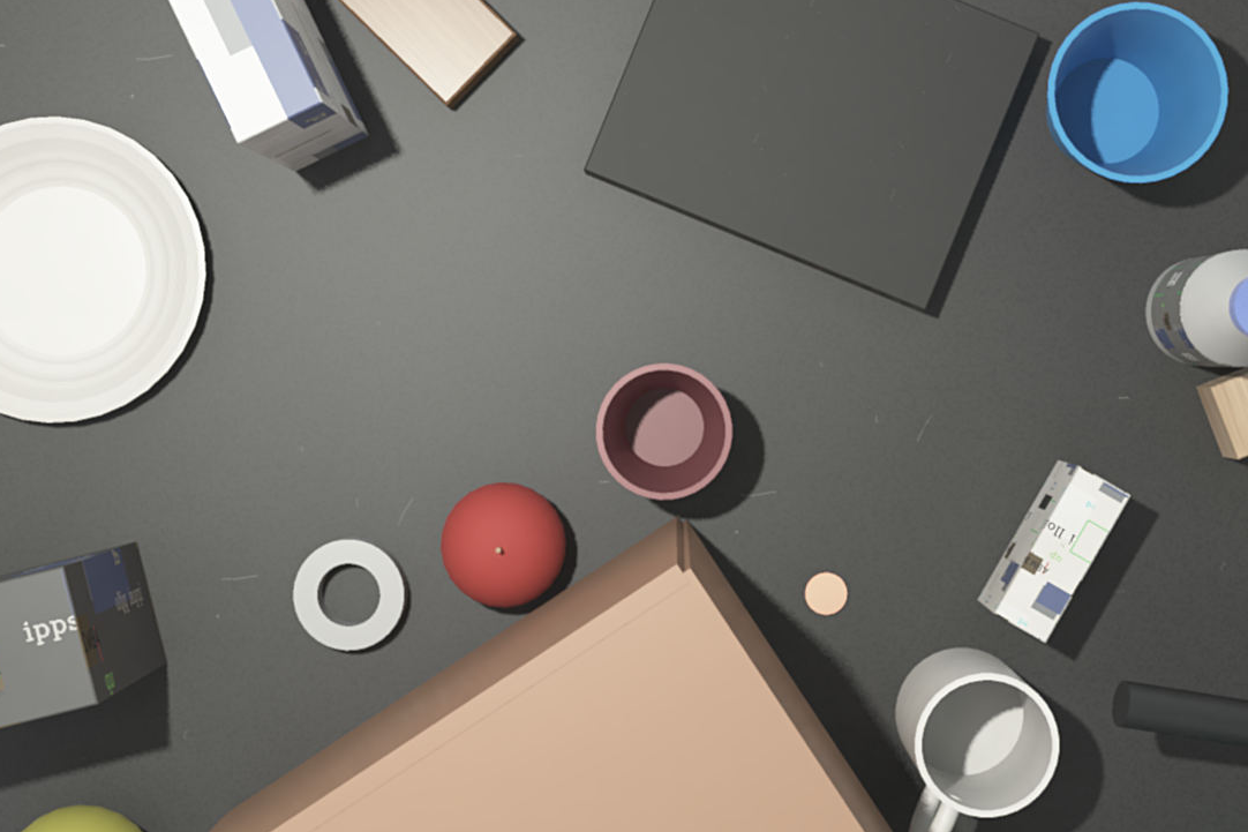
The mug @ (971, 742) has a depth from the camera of 1.4m.
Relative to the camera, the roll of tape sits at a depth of 1.3m.
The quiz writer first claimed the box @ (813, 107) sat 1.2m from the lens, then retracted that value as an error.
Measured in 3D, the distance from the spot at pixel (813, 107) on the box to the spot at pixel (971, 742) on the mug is 0.3m.
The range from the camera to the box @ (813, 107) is 1.3m.
